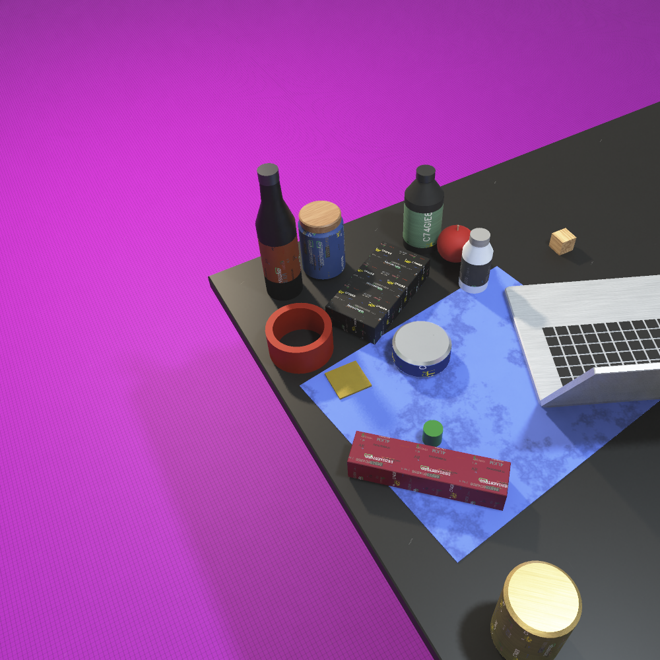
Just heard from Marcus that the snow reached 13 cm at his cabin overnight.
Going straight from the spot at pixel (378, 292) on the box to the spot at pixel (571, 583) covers 51 cm.
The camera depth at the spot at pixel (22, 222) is 227.7 cm.
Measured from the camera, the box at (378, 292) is 103.3 cm away.
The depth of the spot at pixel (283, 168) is 240.2 cm.
